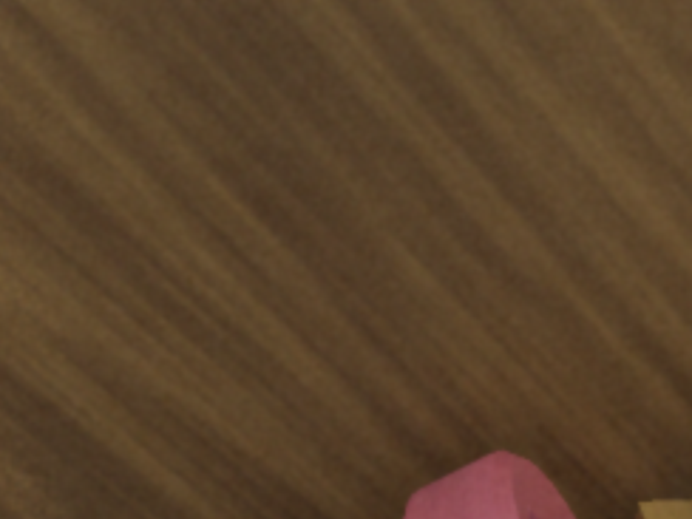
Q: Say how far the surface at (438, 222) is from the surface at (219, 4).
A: about 3.2 centimeters
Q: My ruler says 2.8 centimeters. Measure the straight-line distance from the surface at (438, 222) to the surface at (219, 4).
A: 2.8 centimeters
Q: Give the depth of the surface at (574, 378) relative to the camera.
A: about 9.3 centimeters
